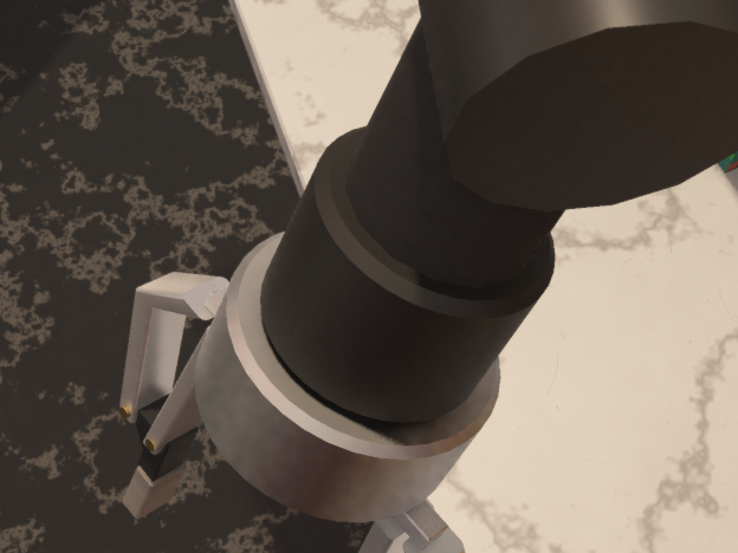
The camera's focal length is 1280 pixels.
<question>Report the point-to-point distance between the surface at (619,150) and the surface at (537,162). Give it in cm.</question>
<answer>1.7</answer>
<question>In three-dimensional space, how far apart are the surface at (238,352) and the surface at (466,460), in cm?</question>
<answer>42</answer>
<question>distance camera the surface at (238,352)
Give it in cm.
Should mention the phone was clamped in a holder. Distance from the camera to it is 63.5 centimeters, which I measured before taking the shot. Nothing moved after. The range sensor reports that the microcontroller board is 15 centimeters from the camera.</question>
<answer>63.5</answer>
